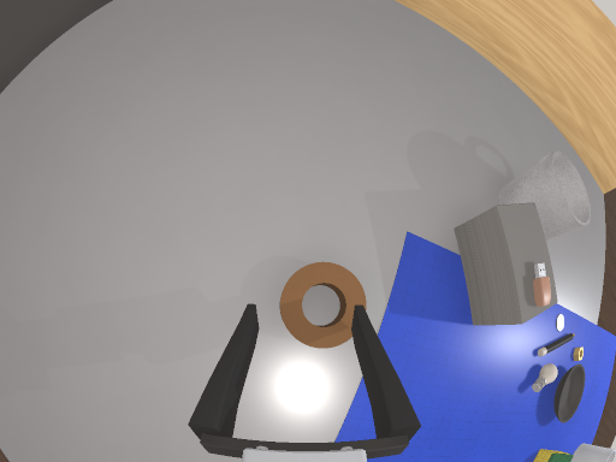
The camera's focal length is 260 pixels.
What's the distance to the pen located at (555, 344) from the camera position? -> about 0.2 m
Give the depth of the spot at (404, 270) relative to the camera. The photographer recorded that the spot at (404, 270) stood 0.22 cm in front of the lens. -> Roughly 0.22 m. The 0.22 cm figure must have the wrong number or unit.
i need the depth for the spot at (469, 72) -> about 0.33 m
